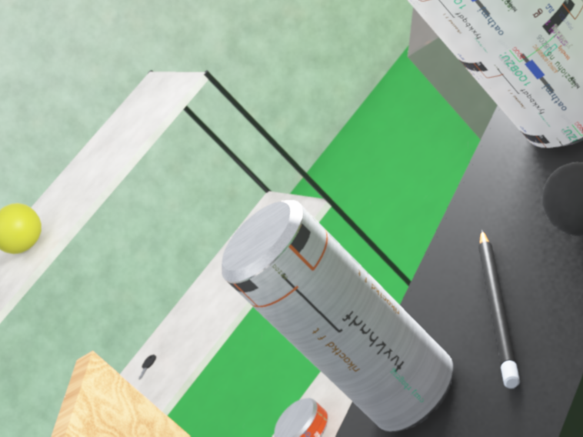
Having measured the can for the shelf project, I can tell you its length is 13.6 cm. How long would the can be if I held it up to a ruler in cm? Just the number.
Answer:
13.6
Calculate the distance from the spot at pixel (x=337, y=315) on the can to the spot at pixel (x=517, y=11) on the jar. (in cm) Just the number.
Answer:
19.8
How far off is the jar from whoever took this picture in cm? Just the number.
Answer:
84.4
